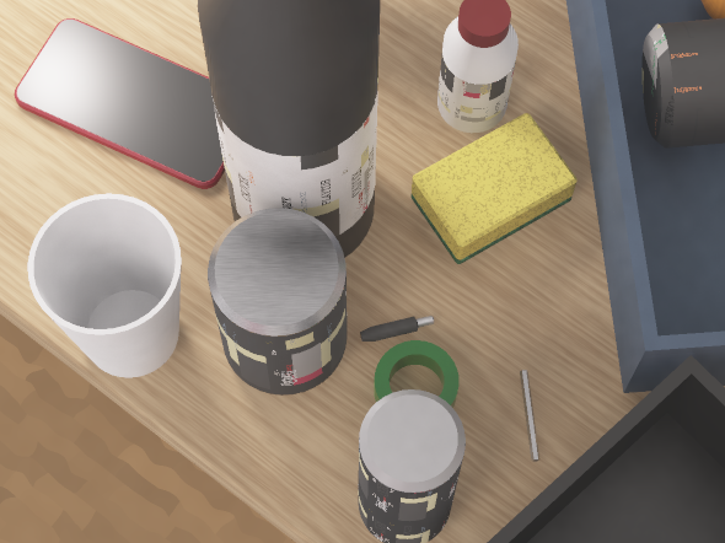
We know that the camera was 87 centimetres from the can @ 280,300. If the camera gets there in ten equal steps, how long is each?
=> That would be 8.7 centimetres.
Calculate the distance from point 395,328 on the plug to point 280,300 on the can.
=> 12.7 centimetres
